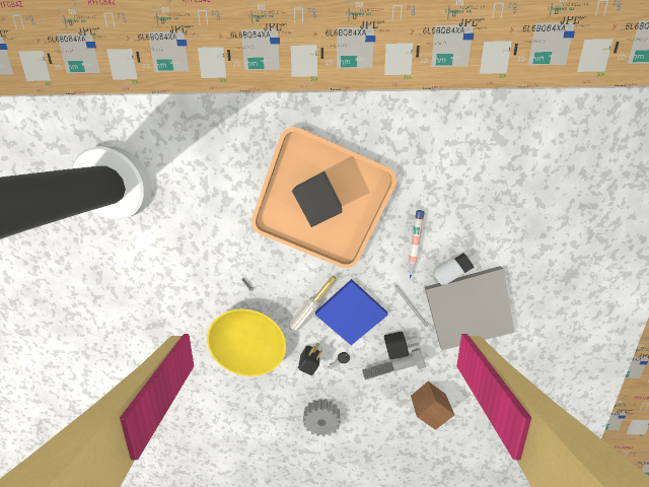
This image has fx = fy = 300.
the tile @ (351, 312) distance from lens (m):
0.425
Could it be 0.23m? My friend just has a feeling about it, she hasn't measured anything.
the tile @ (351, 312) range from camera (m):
0.425
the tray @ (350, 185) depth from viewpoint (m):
0.375
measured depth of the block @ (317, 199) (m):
0.339
